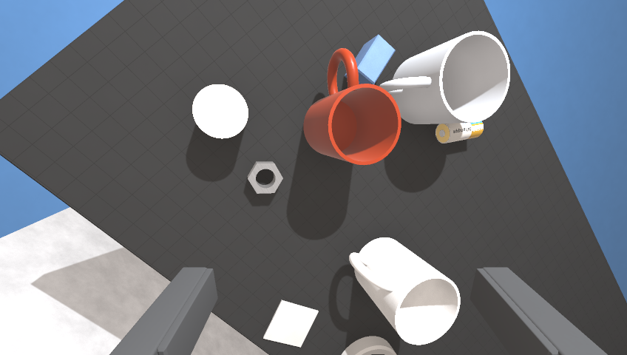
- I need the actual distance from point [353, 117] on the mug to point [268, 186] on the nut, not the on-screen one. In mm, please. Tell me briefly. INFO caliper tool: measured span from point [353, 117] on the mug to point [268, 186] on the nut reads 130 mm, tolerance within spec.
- It's 130 mm, as stated.
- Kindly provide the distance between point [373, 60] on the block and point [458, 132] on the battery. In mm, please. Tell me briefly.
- I get 146 mm.
